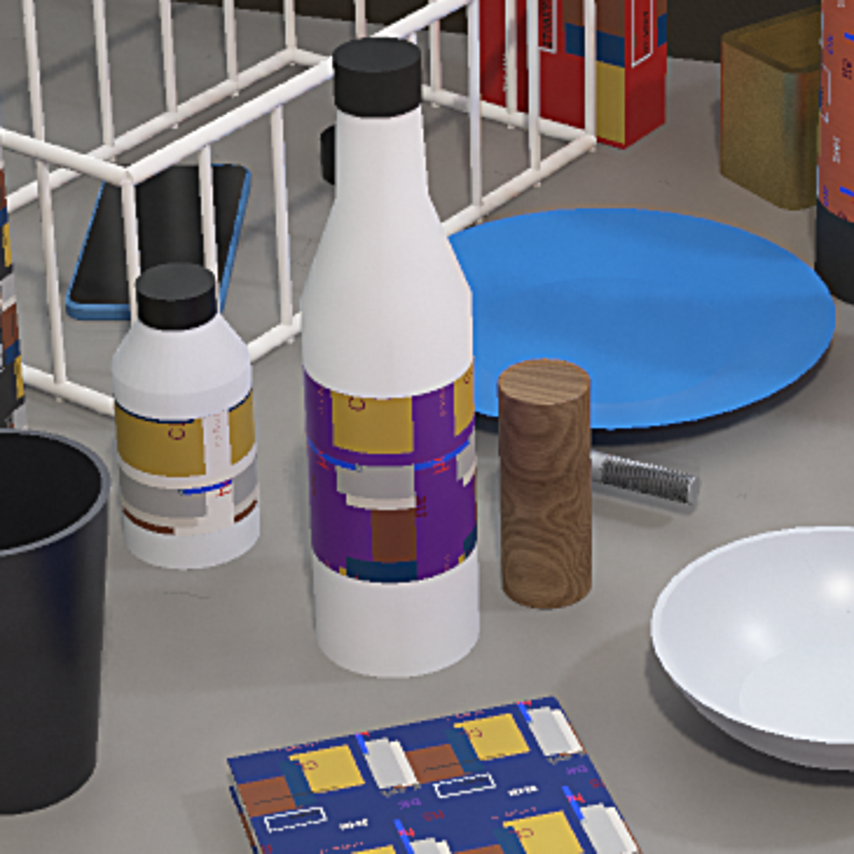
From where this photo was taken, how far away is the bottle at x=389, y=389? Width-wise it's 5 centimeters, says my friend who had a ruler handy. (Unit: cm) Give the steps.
Real span ~ 5.0 cm (as stated)
Edge pixels: (304, 360), (472, 355)
Apparent span = sqrt((472 - 304)**2 + (360 - 355)**2) = 168 px
Focal length ~ 3260 px
Depth = focal length * real span / apparent span = 3260 * 5.0 / 168 = 97.0 cm
